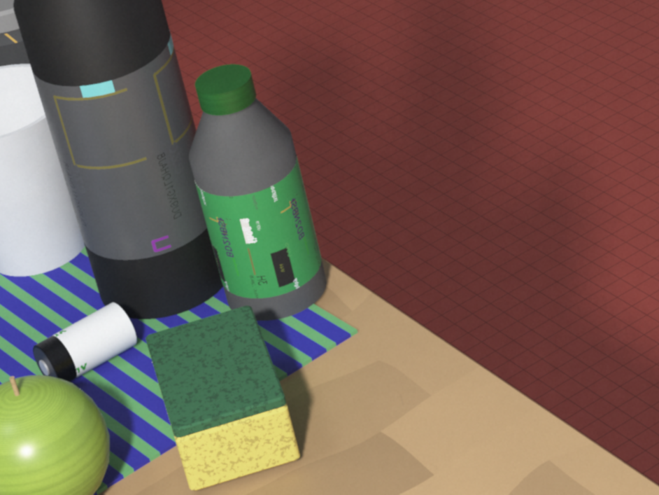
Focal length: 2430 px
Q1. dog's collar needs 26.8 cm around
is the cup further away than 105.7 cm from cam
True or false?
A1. True.

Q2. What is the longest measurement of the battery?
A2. 5.4 cm.

